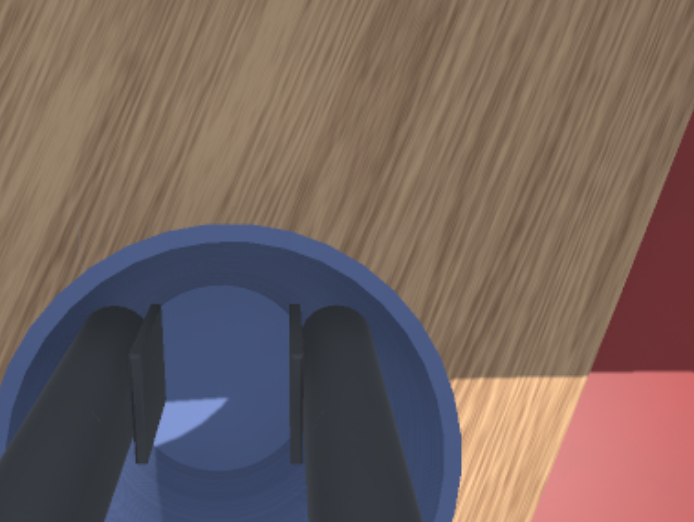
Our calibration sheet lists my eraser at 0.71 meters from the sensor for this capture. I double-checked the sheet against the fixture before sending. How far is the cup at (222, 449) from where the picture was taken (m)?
About 0.2 meters
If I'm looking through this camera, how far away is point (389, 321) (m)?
About 0.13 meters
